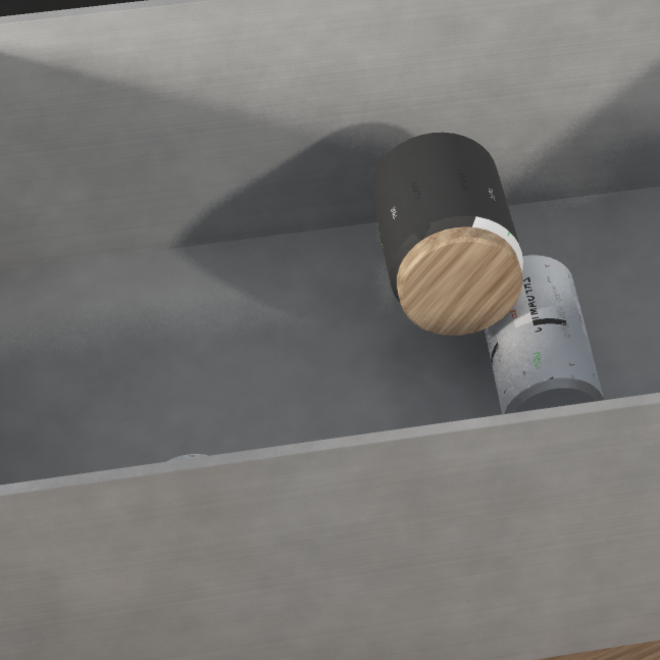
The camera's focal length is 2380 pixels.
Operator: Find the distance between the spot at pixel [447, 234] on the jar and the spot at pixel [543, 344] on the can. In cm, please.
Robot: 10 centimeters
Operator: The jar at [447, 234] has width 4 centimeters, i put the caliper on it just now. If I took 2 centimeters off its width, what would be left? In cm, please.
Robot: 2 centimeters
